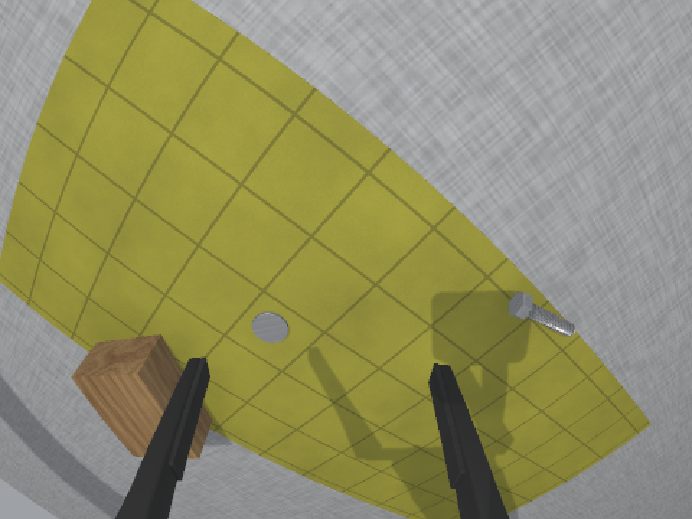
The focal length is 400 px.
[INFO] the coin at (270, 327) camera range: 207 mm
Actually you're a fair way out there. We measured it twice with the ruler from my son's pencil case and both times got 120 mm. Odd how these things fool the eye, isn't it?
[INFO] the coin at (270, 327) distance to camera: 120 mm
